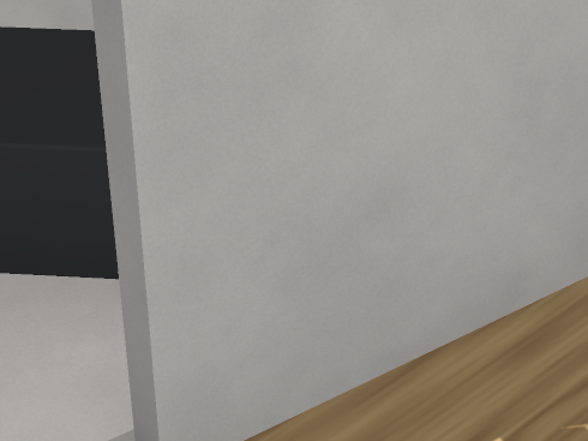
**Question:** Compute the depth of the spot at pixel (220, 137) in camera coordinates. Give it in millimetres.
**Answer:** 328 millimetres.

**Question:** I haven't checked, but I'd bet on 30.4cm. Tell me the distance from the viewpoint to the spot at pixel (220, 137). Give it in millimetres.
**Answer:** 328 millimetres.

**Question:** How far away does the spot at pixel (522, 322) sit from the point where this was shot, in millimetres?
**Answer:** 428 millimetres.

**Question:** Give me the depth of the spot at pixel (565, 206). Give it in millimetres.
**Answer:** 417 millimetres.

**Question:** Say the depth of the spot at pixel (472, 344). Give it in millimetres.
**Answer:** 421 millimetres.

